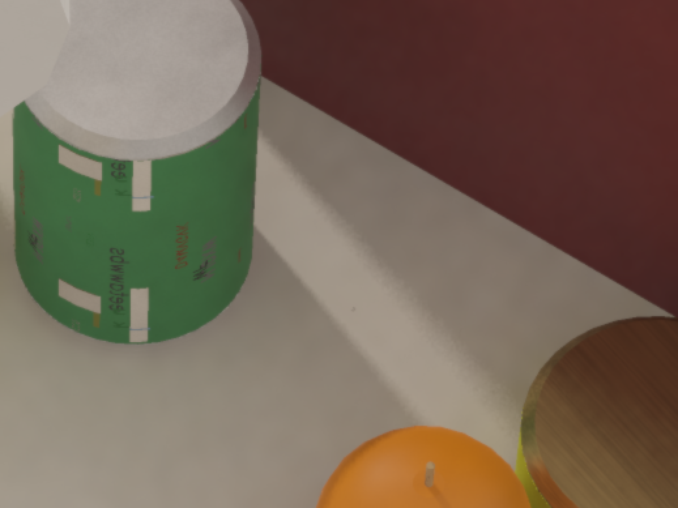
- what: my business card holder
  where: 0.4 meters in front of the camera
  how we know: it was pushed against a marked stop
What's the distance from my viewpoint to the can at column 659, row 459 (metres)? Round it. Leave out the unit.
1.8
